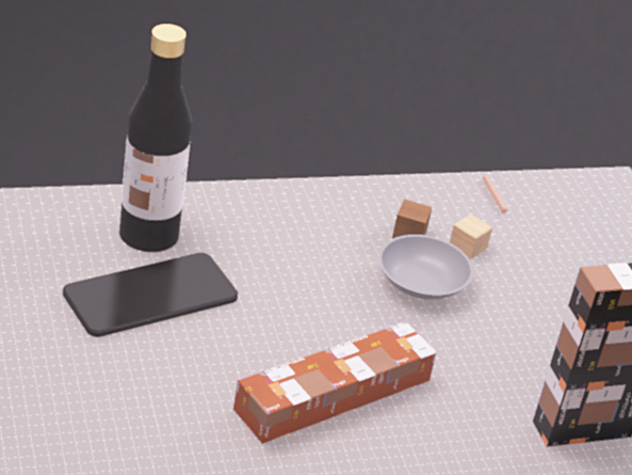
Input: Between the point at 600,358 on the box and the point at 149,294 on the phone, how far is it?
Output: 0.43 m
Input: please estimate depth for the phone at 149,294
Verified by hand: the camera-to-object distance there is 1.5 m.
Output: 1.5 m
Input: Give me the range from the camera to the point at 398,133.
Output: 3.2 m
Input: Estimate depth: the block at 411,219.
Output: 1.62 m
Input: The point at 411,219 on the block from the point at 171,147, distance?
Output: 0.27 m
